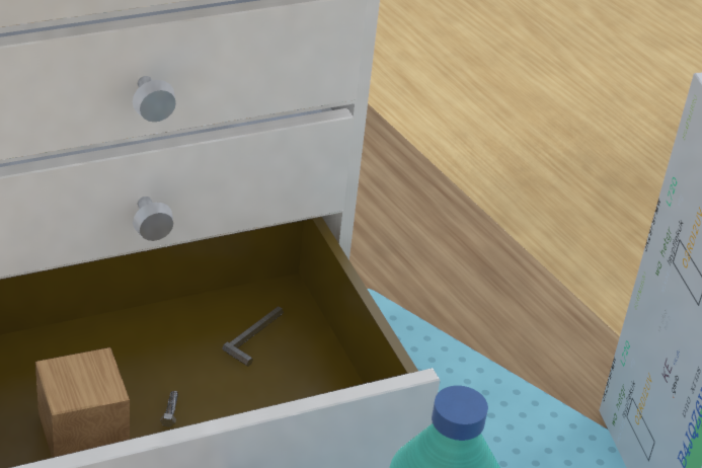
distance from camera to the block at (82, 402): 100 cm
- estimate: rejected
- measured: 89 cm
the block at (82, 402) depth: 89 cm
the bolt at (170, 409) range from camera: 95 cm
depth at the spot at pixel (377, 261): 111 cm
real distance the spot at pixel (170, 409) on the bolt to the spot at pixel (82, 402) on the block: 7 cm
